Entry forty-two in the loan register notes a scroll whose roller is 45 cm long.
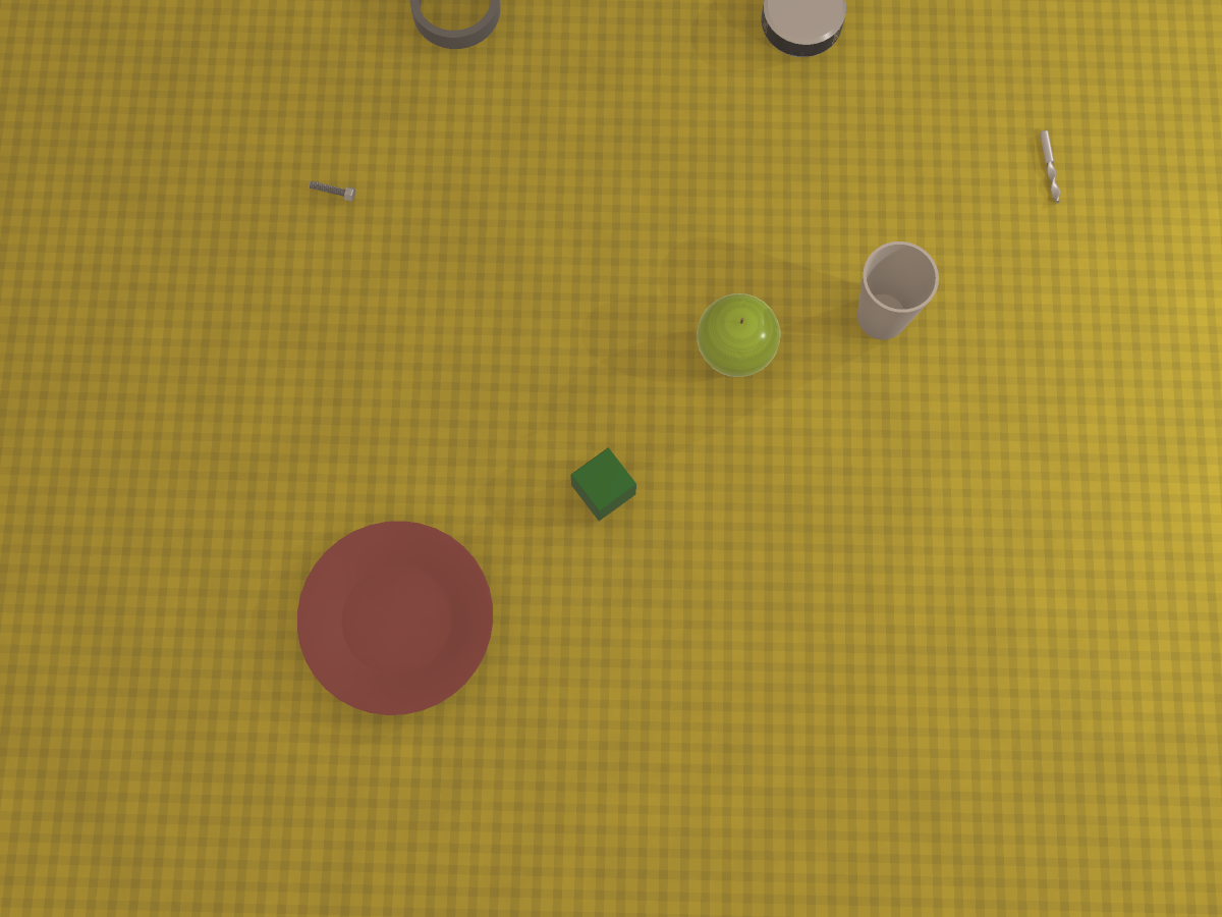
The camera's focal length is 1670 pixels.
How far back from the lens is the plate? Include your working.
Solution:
Actual span ≈ 18.2 cm
Endpoints: (297, 617), (492, 617)
Apparent span = 492 - 297 = 195 px
Depth = focal length · actual span / apparent span = 1670 · 18.2 / 195 = 155.9 cm
